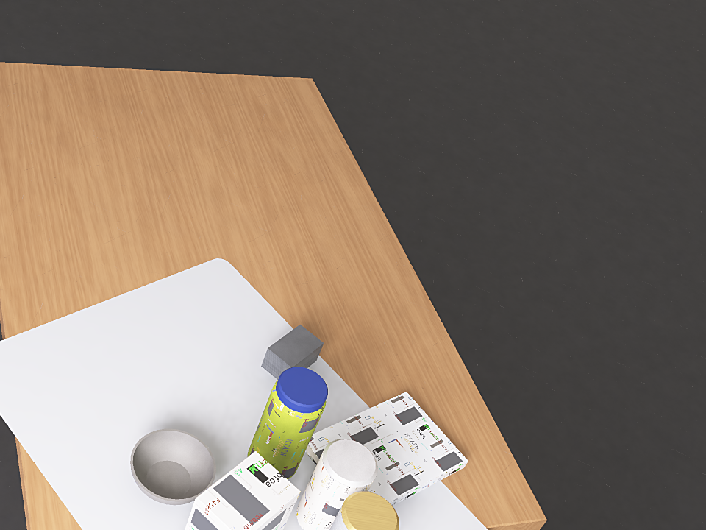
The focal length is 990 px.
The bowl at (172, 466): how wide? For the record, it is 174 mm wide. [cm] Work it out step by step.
Actual size = 17.4 cm (given)
No estimate is needed, so the answer is 17.4 cm.
